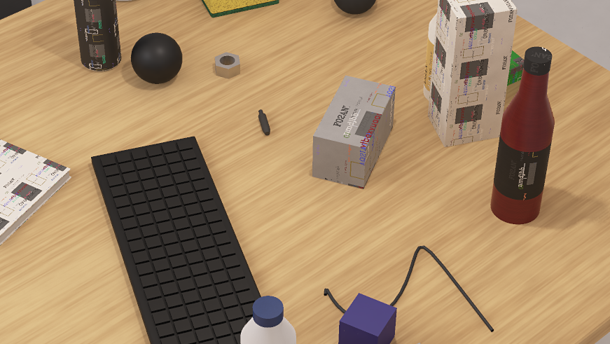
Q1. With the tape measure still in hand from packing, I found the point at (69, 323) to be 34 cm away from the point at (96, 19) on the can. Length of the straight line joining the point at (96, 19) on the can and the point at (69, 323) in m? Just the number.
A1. 0.34

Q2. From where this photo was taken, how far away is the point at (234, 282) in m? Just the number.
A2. 1.18

